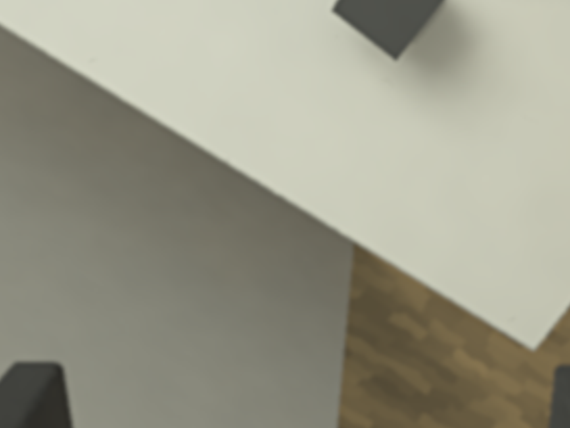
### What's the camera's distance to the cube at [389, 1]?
About 390 mm.

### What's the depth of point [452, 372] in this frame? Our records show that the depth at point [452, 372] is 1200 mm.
1200 mm.

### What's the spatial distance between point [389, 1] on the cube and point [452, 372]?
About 917 mm.

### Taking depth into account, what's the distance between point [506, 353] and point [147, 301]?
About 618 mm.

